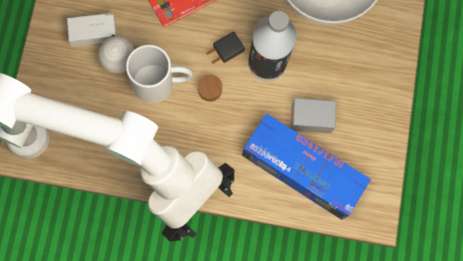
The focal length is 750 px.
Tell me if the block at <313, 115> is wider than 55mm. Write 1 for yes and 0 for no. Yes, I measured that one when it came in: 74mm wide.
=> 1
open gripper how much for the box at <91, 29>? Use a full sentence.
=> The width of the box at <91, 29> is 50mm.
